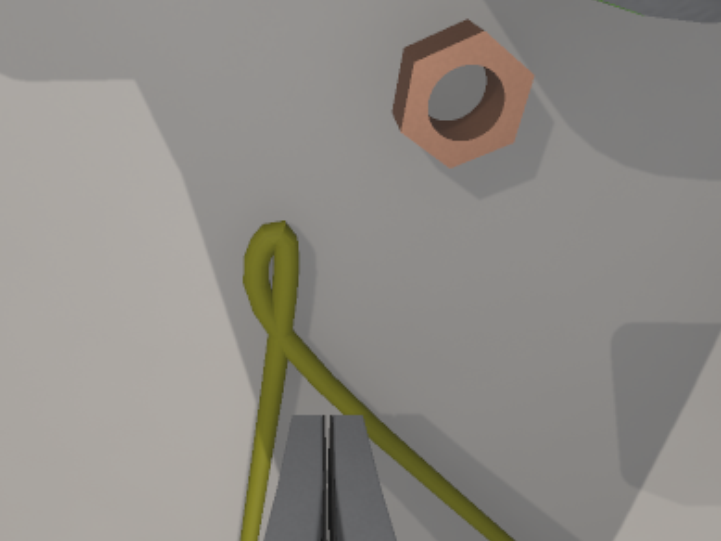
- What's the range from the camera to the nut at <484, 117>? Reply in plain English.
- The depth of the nut at <484, 117> is 0.096 m.
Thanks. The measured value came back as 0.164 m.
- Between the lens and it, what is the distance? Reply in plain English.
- The camera sees the nut at <484, 117> at a depth of 0.164 m.
